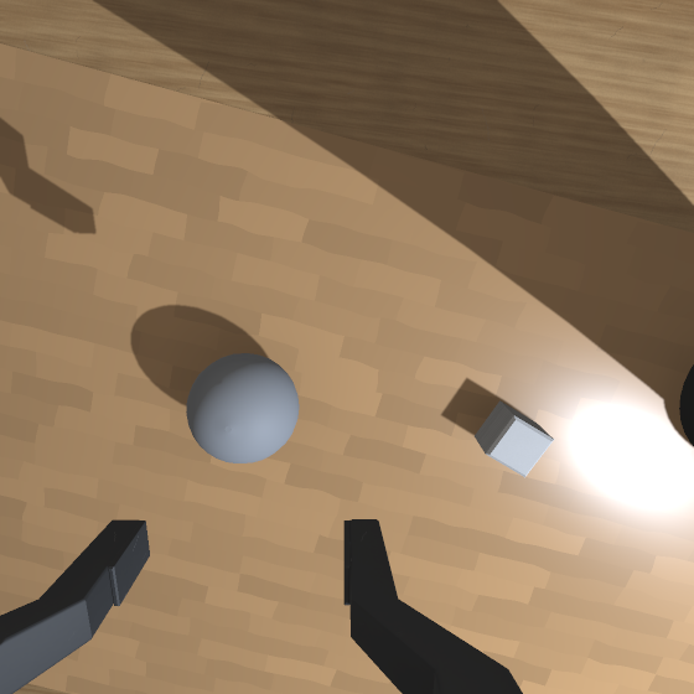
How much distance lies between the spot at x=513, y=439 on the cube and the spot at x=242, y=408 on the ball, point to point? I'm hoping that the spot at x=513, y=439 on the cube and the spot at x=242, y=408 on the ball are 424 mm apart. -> 141 mm.
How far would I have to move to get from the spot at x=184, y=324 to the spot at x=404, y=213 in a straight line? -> 137 mm.
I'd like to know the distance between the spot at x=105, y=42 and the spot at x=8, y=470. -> 252 mm.
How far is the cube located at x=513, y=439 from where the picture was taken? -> 228 mm.
